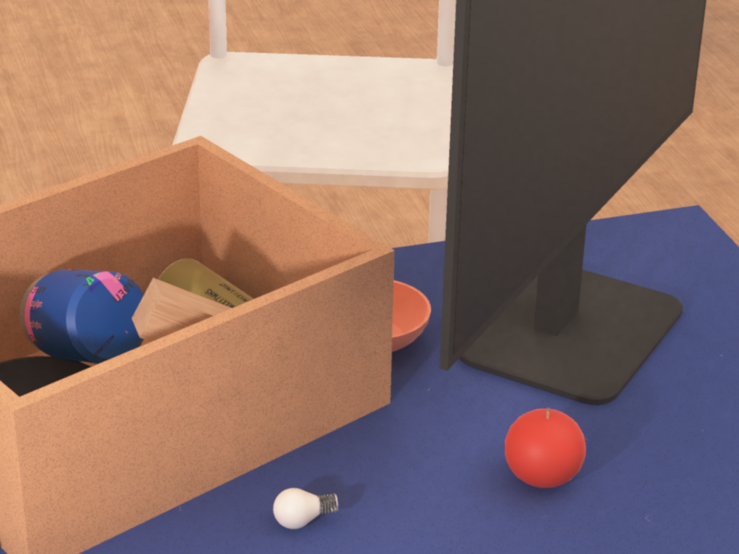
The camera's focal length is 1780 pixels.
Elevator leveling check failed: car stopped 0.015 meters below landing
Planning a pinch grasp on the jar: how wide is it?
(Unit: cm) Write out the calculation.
Depth: about 162.1 cm
Opposite edges: (79, 361), (84, 270)
Span in the image = sqrt((84 - 79)^2 + (361 - 270)^2) = 91 px
Real span = depth * span in the image / focal length = 162.1 * 91 / 1780 = 8.3 cm
